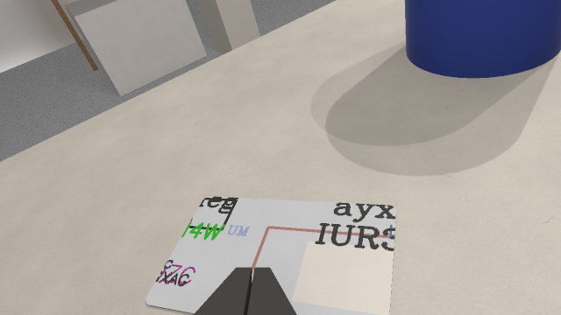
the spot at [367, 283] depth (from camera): 0.12 meters
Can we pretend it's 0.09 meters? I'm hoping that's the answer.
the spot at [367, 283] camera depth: 0.12 meters
